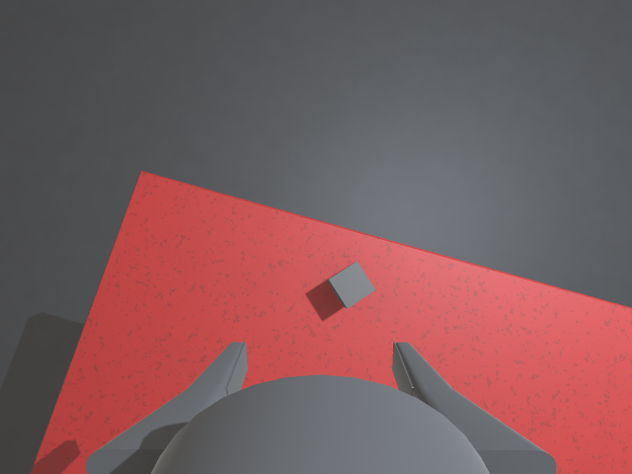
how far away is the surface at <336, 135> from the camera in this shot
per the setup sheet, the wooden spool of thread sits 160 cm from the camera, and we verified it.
109 cm.
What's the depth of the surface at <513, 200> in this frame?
108 cm.
